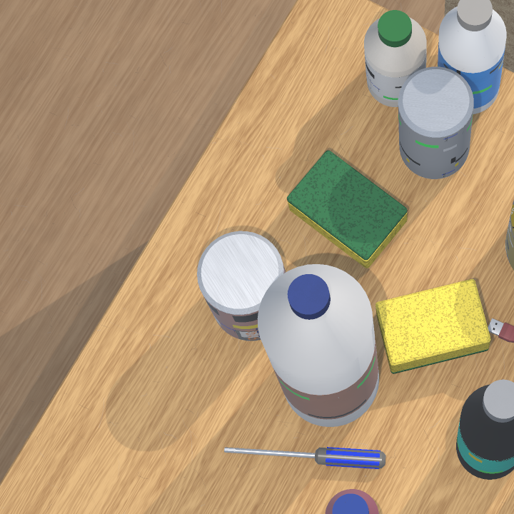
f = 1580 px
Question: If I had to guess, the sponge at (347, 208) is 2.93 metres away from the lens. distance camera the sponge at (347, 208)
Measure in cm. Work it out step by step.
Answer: True span ≈ 9.9 cm
Edges: (304, 176), (390, 241)
Span in the image = √((390 − 304)² + (241 − 176)²) = 108 px
Distance from the camera = focal length × true span / span in the image = 1580 × 9.9 / 108 = 144.8 cm
